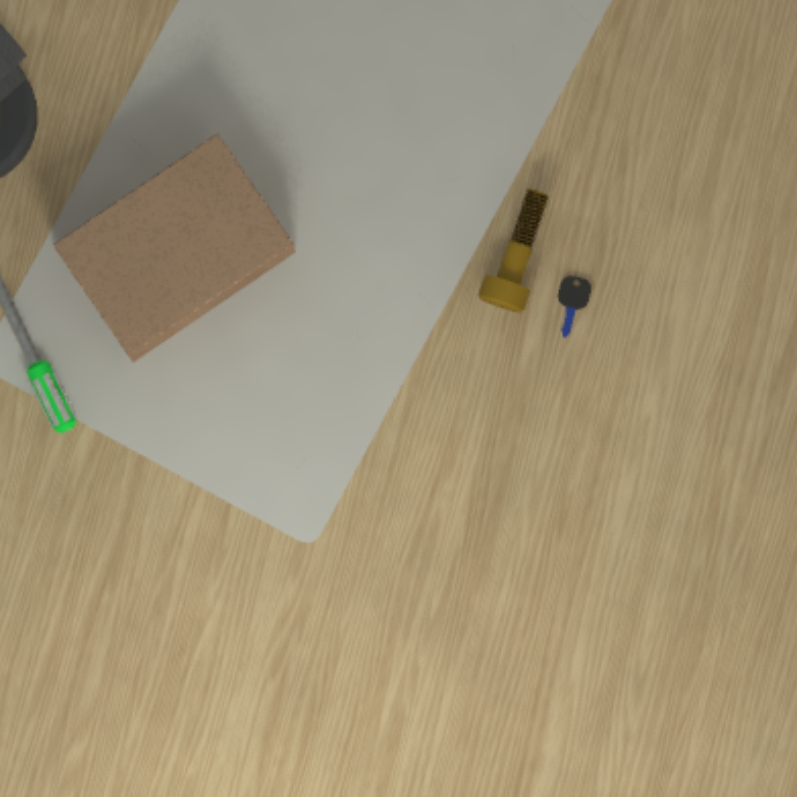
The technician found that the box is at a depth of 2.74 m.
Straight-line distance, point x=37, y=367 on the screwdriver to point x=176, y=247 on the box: 0.12 m.
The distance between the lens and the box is 2.74 m.
